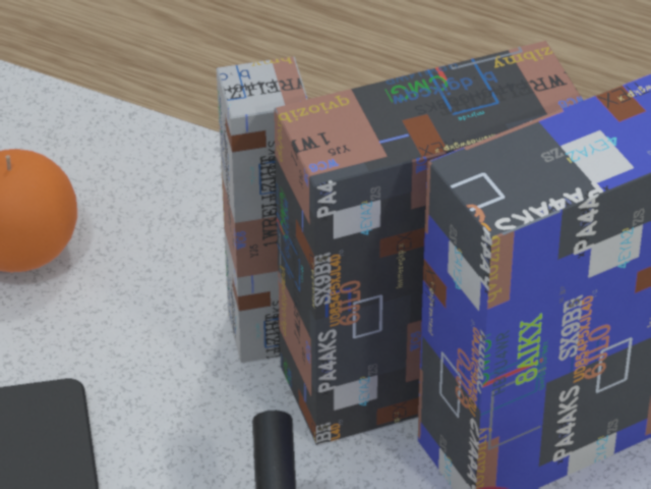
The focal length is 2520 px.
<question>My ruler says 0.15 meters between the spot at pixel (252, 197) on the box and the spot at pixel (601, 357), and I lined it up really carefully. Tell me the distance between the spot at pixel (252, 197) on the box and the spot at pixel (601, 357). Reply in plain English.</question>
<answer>Straight line: 0.15 meters.</answer>
